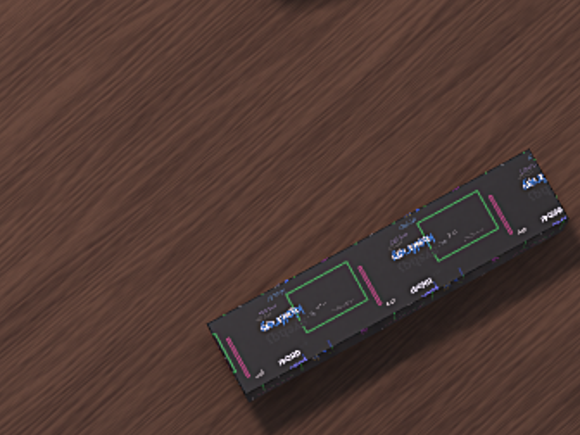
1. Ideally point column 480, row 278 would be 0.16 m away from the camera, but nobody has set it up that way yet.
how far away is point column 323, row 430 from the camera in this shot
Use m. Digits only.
1.3
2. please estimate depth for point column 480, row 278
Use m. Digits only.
1.31
